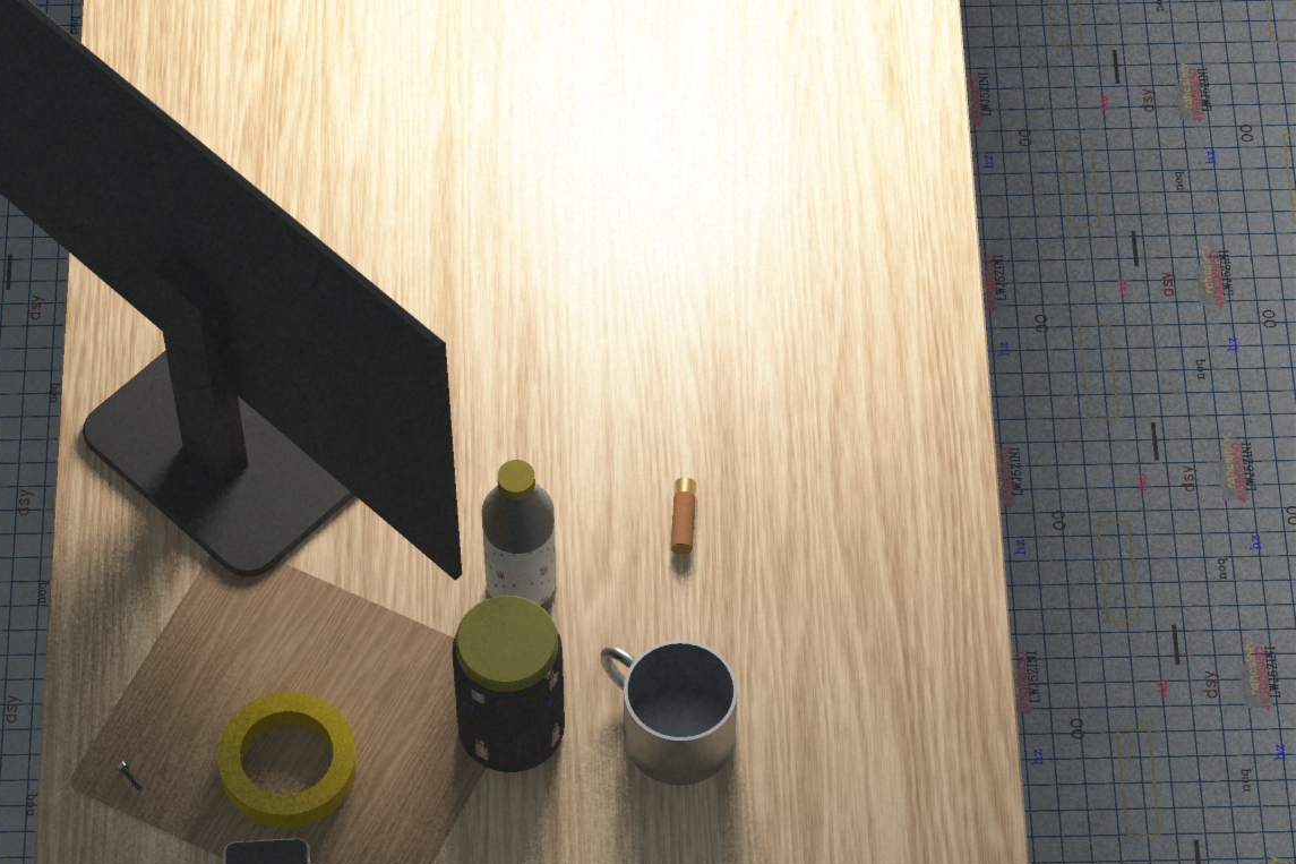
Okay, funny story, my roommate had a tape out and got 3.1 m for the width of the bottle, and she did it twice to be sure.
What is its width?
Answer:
Roughly 0.06 m. The 3.1 m figure must have the wrong number or unit.
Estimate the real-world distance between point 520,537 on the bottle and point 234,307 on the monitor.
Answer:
Around 0.29 m.
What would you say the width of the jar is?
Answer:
Around 0.09 m.
